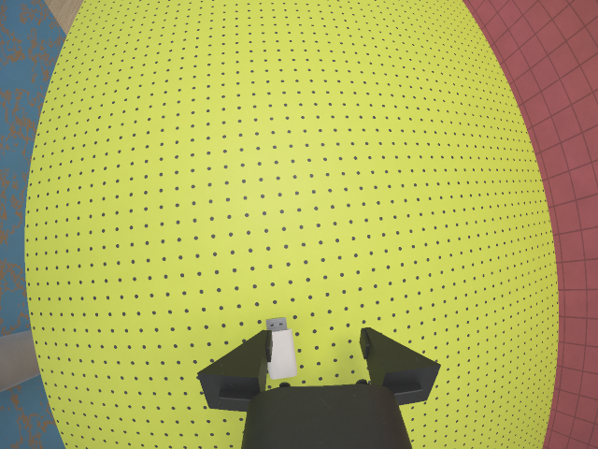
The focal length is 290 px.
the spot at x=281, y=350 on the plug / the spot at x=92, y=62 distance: 12.7 inches
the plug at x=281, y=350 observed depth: 7.2 inches
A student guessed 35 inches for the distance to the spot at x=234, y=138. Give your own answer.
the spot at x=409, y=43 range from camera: 10.2 inches
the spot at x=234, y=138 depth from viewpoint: 8.3 inches
